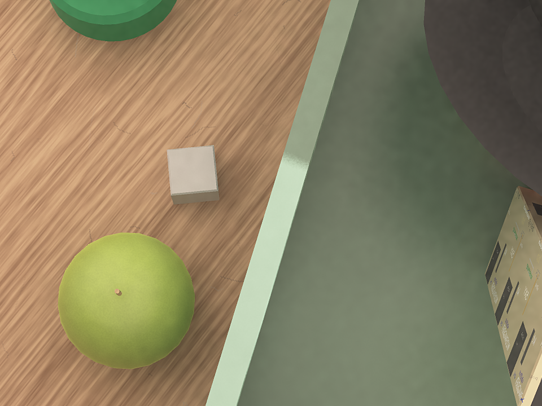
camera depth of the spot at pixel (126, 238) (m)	0.526
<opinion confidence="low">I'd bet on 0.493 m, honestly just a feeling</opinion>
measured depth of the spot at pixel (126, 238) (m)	0.526
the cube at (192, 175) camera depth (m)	0.562
